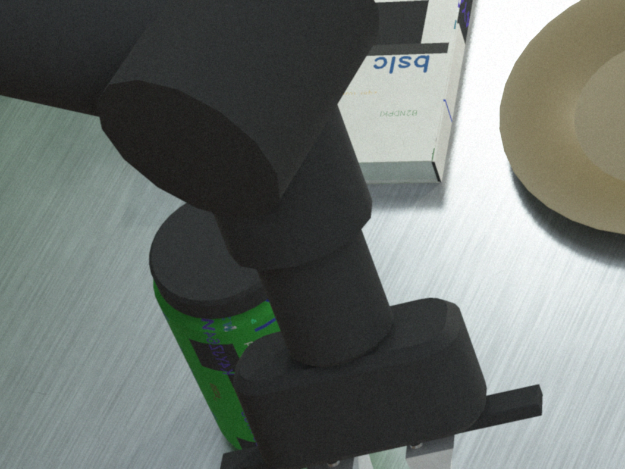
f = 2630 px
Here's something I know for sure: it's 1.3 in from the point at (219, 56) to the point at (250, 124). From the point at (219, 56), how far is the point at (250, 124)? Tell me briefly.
Straight line: 1.3 in.
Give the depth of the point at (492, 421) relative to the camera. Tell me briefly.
50.1 in.
